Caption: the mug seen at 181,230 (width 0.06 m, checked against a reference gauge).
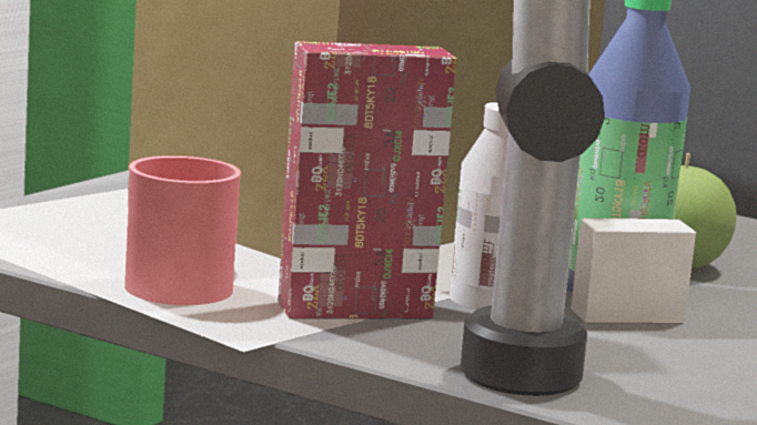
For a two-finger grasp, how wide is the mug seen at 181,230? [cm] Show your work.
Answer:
True size = 6.0 cm (from the question)
No estimate is needed, so the answer is 6.0 cm.
